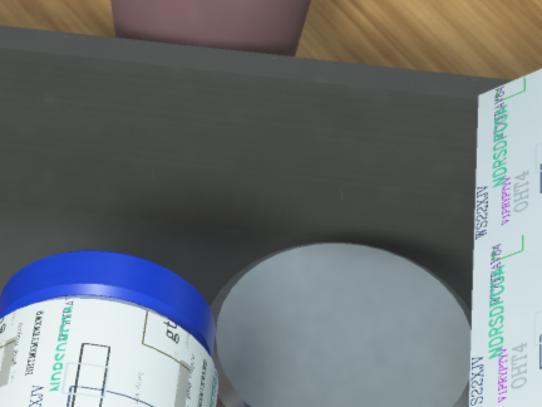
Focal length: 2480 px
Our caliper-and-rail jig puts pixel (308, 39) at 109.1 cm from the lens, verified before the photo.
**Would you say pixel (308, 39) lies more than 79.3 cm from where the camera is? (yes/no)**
yes

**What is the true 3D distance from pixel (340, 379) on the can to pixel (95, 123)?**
14.8 cm

